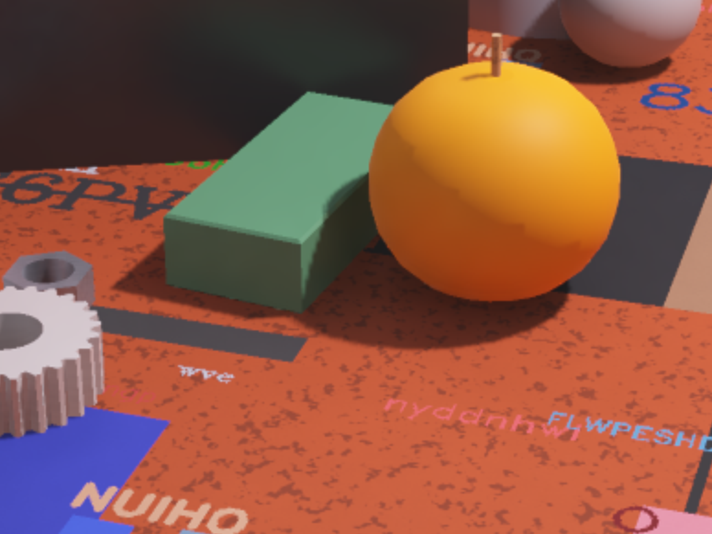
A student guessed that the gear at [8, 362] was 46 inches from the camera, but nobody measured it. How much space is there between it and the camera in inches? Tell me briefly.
Approximately 18.5 inches.
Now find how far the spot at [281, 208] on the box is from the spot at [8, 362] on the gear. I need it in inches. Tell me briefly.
roughly 3.5 inches
